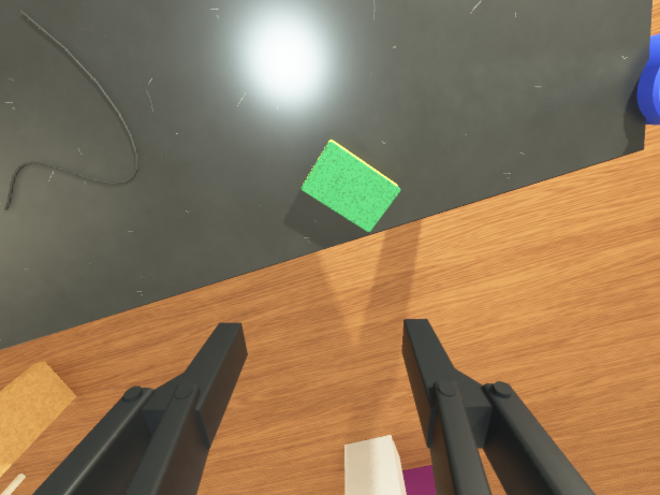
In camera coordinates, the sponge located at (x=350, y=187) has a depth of 32.7 centimeters.
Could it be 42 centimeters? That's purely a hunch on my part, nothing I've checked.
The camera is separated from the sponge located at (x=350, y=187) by 32.7 centimeters.
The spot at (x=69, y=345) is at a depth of 167.8 centimeters.
